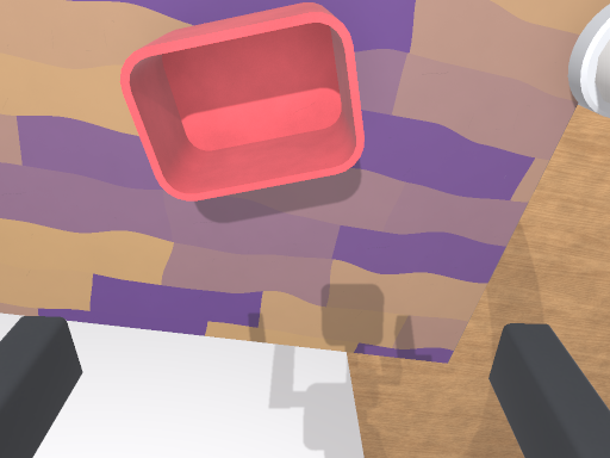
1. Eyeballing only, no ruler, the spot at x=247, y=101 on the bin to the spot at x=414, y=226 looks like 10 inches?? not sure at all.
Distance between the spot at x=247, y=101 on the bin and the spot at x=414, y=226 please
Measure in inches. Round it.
7 inches.
